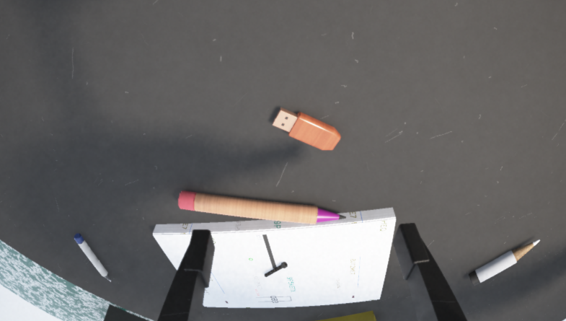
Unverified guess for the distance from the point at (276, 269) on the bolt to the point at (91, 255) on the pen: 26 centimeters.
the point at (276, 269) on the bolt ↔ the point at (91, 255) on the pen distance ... 22.8 centimeters.
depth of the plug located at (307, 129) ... 19.1 centimeters.
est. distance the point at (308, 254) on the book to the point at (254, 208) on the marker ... 7.4 centimeters.
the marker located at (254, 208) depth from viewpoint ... 23 centimeters.
